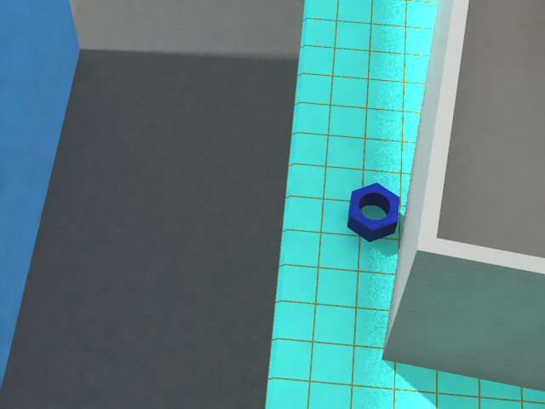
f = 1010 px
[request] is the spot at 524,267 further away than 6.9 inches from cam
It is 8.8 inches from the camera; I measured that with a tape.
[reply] Yes.
